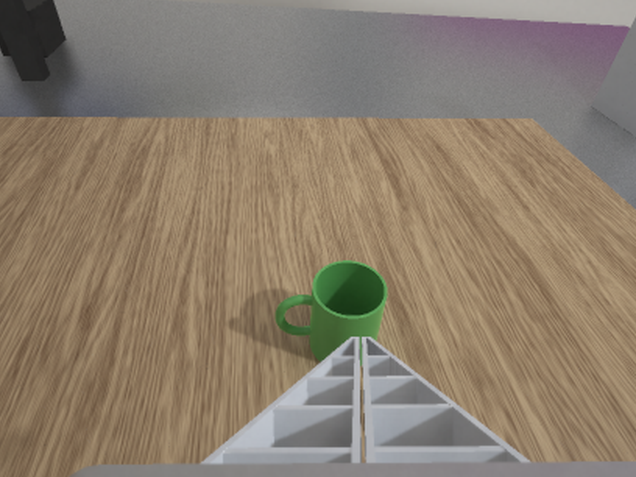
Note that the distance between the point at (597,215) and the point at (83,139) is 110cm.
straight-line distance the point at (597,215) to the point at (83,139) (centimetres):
110
